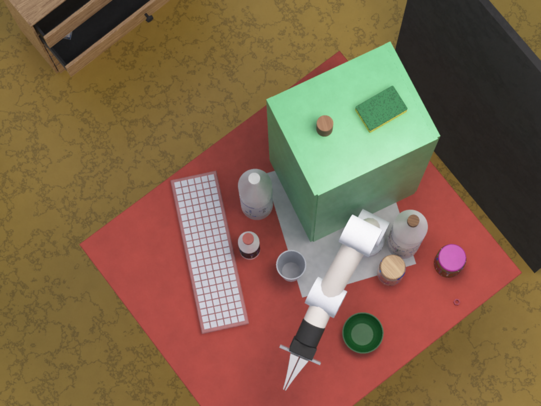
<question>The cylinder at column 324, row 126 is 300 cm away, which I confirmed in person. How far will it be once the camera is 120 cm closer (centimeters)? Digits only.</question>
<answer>180</answer>
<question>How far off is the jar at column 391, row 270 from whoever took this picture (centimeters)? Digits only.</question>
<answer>345</answer>
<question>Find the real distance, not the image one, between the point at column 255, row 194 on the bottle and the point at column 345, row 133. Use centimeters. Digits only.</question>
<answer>39</answer>
